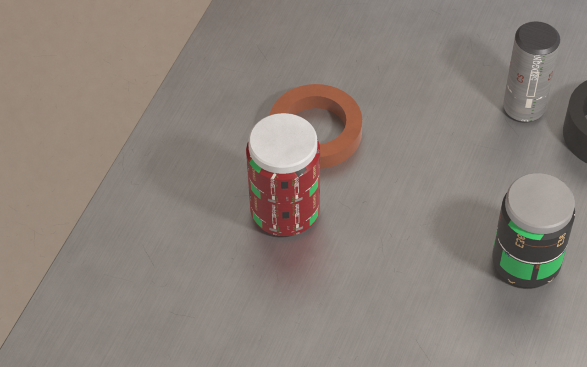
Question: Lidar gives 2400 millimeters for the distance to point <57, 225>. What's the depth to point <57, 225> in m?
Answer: 2.4

